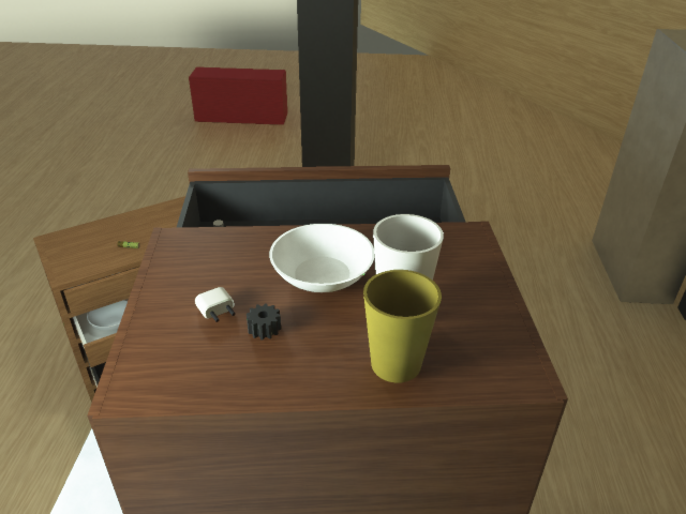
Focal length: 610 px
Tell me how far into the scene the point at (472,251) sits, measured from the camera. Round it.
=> 0.79m
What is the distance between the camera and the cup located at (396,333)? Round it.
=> 0.55m
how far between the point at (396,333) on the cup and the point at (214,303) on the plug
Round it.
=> 0.22m
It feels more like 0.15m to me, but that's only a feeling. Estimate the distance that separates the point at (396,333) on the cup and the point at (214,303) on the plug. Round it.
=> 0.22m
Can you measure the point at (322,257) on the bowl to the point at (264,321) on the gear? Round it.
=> 0.15m
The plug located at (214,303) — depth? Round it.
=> 0.67m
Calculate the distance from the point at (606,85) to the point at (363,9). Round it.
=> 2.68m
